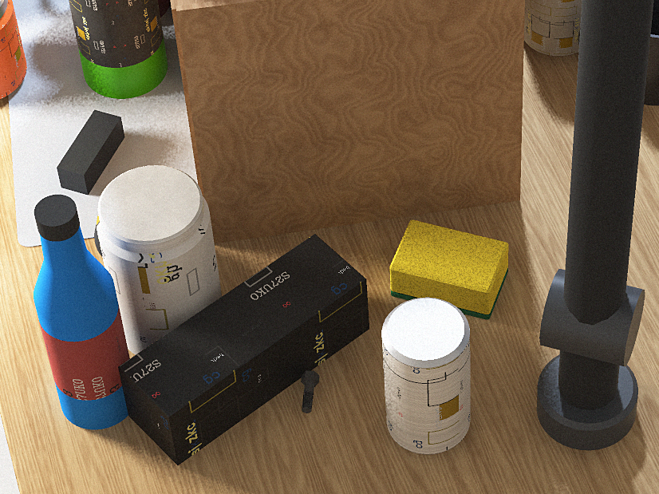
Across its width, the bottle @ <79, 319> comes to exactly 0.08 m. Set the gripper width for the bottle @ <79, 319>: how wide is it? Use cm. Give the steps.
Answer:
Actual size = 8.0 cm (your figure)
No estimate is needed, so the answer is 8.0 cm.
